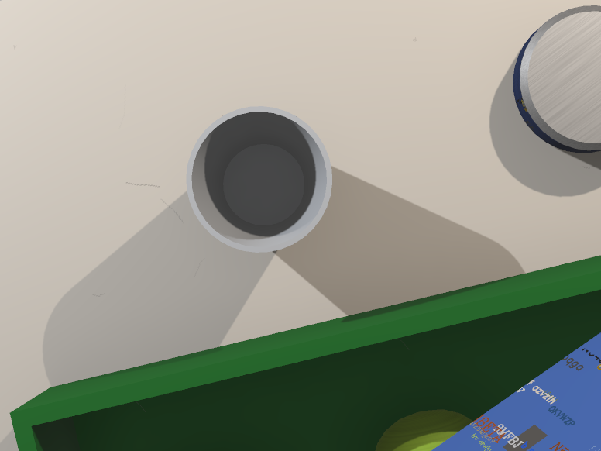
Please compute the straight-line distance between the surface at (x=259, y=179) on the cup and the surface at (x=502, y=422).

220mm

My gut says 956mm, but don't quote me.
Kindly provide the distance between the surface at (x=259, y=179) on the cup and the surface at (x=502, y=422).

220mm

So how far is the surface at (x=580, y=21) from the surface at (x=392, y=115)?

124mm

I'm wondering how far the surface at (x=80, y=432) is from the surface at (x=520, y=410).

277mm

